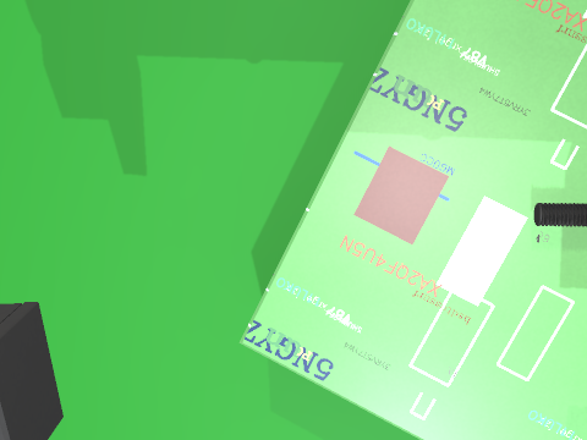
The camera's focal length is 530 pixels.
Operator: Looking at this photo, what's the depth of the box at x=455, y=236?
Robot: 11.6 cm
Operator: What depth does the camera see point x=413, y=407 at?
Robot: 12.1 cm
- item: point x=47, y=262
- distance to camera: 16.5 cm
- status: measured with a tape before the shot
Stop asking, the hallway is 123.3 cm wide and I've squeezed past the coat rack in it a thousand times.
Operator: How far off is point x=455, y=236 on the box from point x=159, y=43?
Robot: 9.8 cm
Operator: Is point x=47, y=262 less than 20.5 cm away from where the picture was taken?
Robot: Yes
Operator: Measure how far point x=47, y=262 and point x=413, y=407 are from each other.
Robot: 11.5 cm
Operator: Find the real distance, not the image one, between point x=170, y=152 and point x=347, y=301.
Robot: 7 cm
